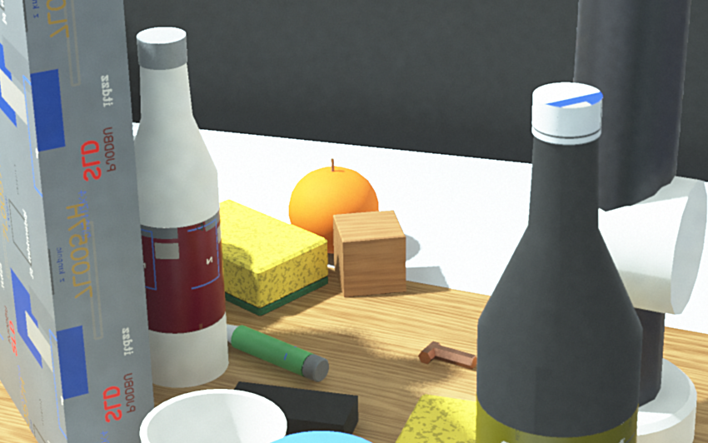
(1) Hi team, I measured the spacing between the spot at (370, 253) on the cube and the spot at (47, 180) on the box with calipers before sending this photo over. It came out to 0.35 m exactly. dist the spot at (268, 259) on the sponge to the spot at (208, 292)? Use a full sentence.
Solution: From the spot at (268, 259) on the sponge to the spot at (208, 292) it is 0.11 m.
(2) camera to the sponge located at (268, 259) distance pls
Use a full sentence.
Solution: Along the camera's viewing axis, the sponge located at (268, 259) is 1.21 m out.
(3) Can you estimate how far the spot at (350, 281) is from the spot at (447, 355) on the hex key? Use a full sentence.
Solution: Between the spot at (447, 355) on the hex key and the spot at (350, 281), the distance is 0.12 m.
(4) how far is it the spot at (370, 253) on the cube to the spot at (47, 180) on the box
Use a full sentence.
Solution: In the real scene, the spot at (370, 253) on the cube and the spot at (47, 180) on the box are separated by 0.35 m, point to point.
